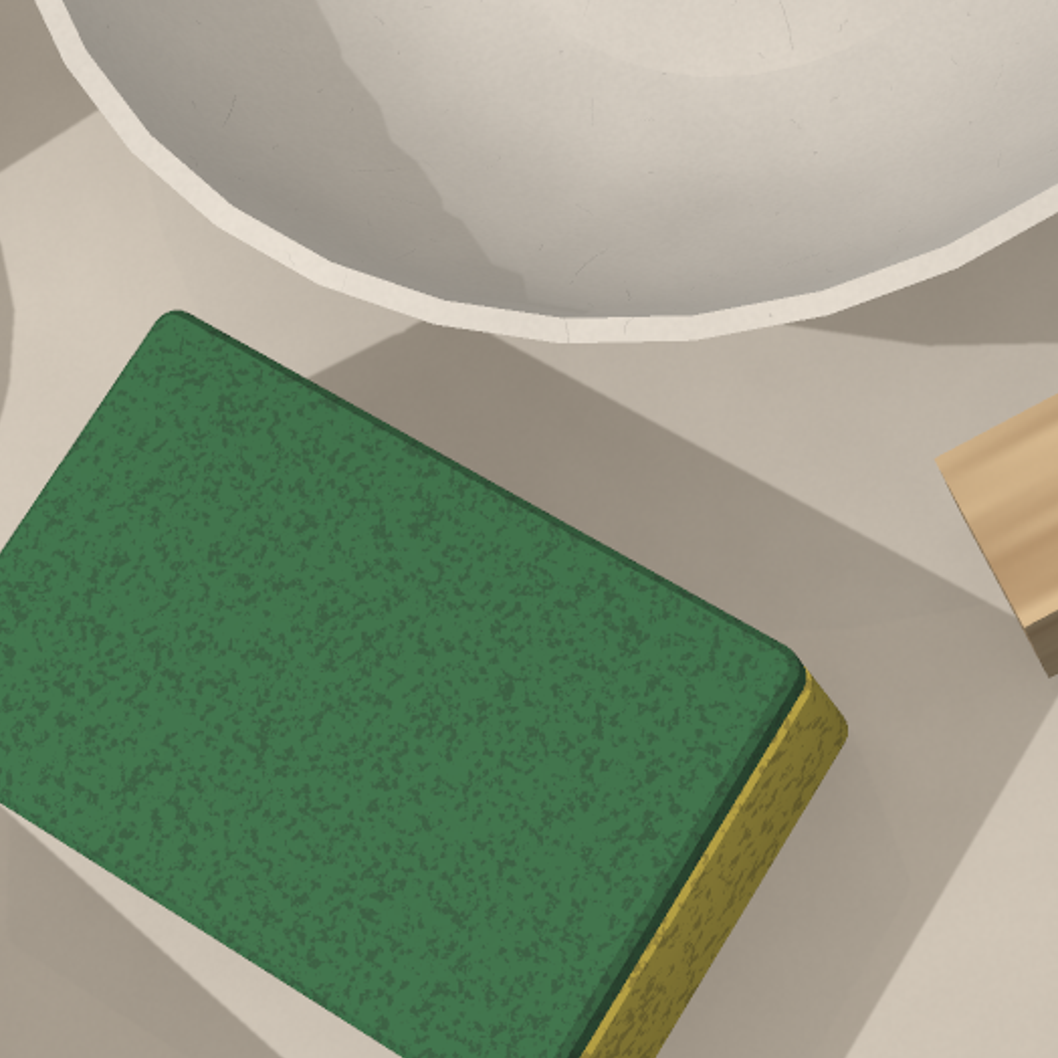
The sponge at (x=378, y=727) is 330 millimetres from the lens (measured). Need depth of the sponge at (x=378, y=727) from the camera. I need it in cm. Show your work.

Distance from the camera ≈ 33.0 cm (your figure)
No estimate is needed, so the answer is 33.0 cm.
